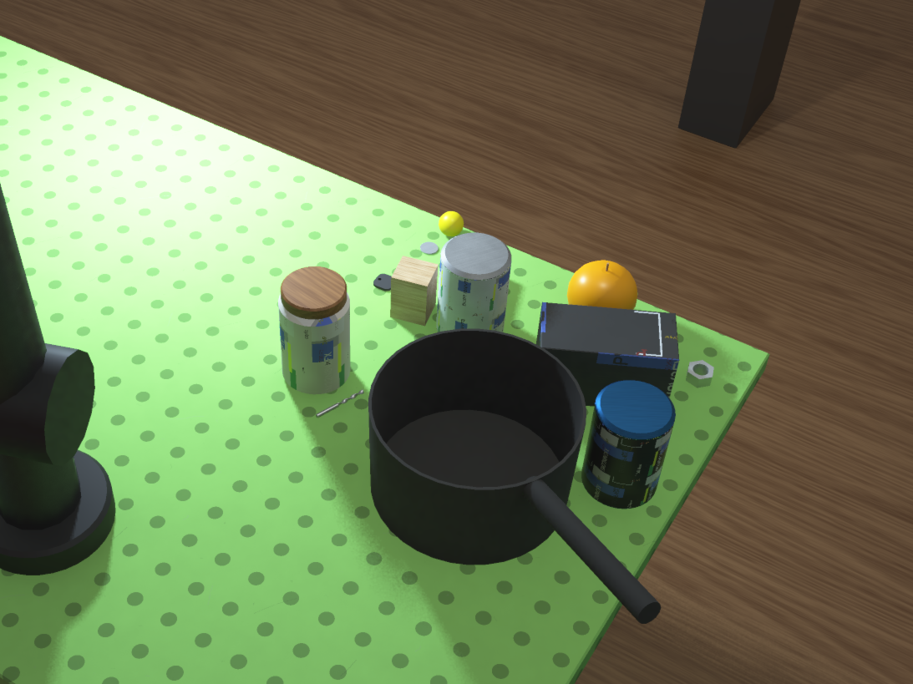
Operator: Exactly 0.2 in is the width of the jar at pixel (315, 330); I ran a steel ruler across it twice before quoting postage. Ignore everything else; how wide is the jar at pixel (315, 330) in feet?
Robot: About 0.2 feet, going by the photo. Is 0.2 in a typo?
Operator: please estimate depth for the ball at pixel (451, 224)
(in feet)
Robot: Around 4.9 feet.
